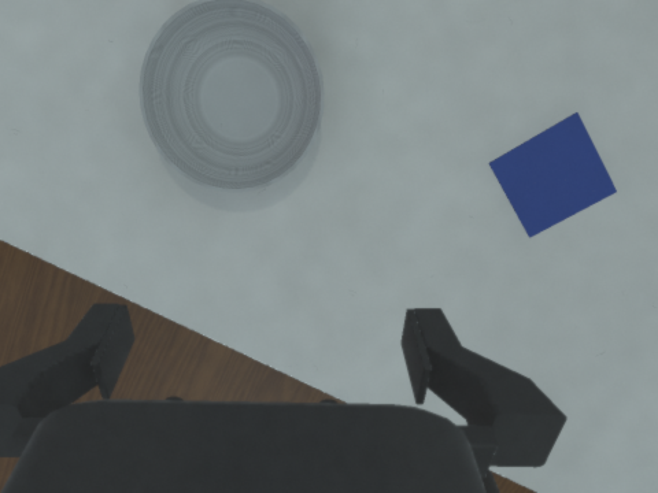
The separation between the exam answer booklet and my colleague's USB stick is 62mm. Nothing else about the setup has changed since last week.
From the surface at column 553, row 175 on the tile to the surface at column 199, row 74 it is 315mm.
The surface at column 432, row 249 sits 438mm from the camera.
